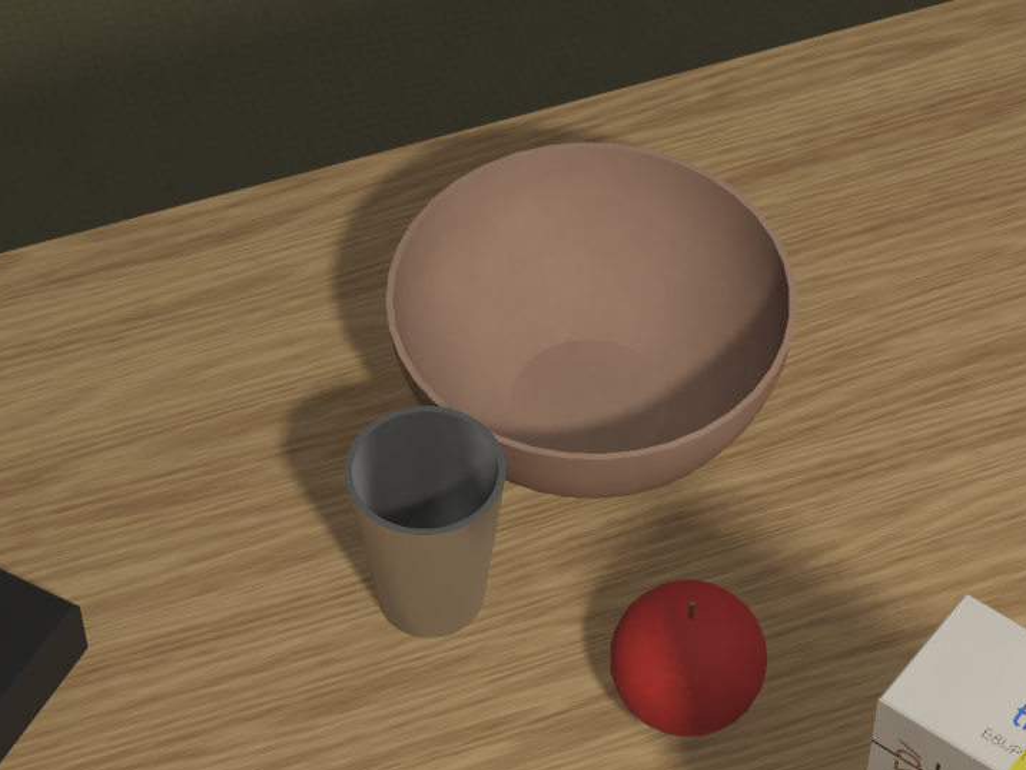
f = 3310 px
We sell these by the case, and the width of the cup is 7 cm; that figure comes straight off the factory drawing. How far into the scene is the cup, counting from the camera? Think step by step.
True size ≈ 7.0 cm, as given
Edges: (352, 508), (494, 533)
Size in pixels = √((494 - 352)² + (533 - 508)²) = 144 px
Distance from the camera = focal length × true size / size in pixels = 3310 × 7.0 / 144 = 160.9 cm
